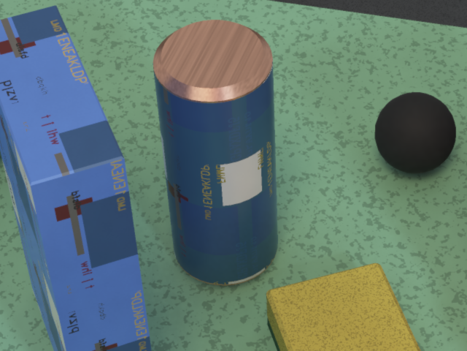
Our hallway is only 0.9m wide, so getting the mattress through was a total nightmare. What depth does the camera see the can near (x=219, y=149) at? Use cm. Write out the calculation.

Physical size ≈ 5.2 cm
Edge pixels: (163, 154), (275, 150)
Size in the image = √((275 − 163)² + (154 − 150)²) = 112 px
Focal length ≈ 1400 px
Depth = focal length × physical size ÷ size in the image = 1400 × 5.2 ÷ 112 = 65.0 cm
